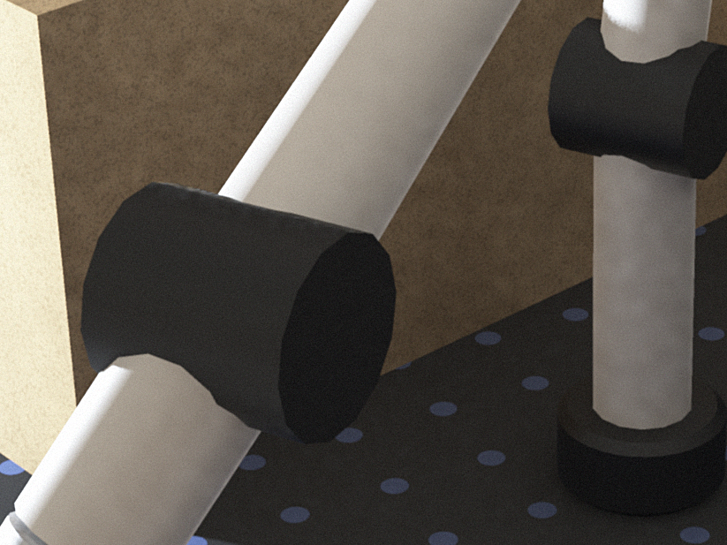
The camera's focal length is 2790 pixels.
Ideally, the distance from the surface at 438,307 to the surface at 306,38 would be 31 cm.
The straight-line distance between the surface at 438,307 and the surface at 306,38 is 17 cm.
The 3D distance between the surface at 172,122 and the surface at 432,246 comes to 17 cm.
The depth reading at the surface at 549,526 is 112 cm.
